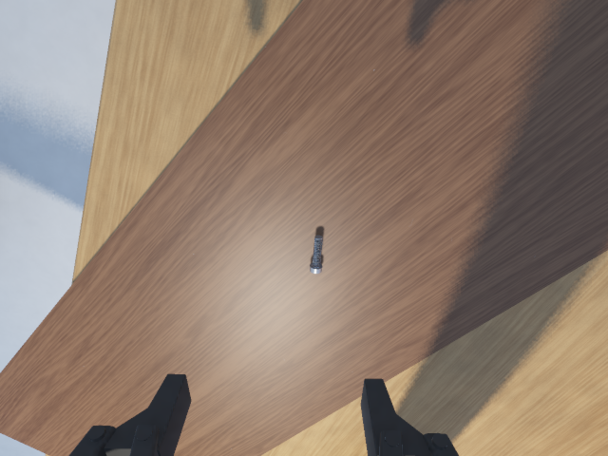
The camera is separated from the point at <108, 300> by 28.9 centimetres.
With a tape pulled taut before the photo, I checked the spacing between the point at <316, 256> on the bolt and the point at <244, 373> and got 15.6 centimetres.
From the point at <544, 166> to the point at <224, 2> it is 22.4 centimetres.
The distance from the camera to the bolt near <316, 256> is 26.4 centimetres.
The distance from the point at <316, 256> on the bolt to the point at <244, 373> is 15.6 centimetres.
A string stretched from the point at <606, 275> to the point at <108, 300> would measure 40.4 centimetres.
